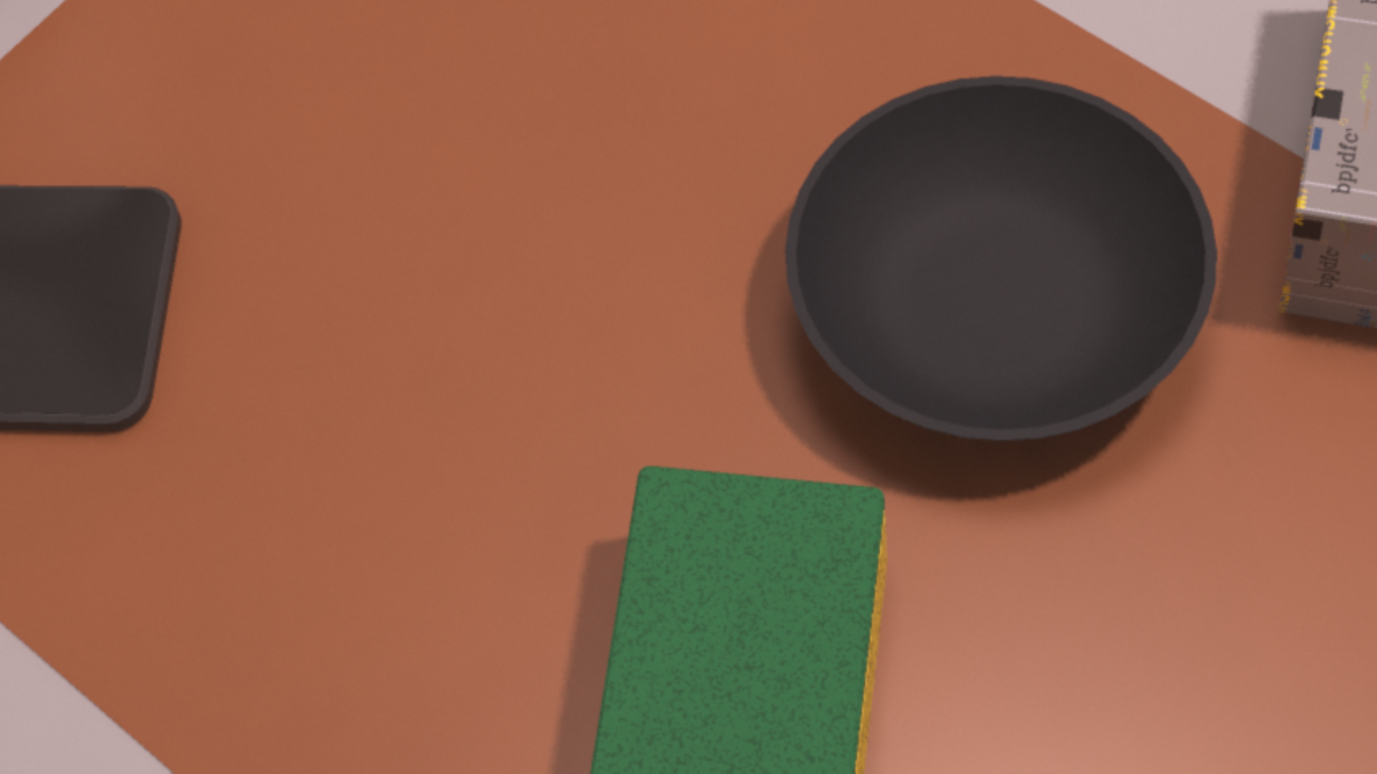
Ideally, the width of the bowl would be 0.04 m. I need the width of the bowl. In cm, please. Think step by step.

Depth: about 81.0 cm
Endpoints: (786, 258), (1216, 258)
Apparent size = 1216 - 786 = 430 px
Focal length: about 3050 px
Actual size = depth * apparent size / focal length = 81.0 * 430 / 3050 = 11.4 cm
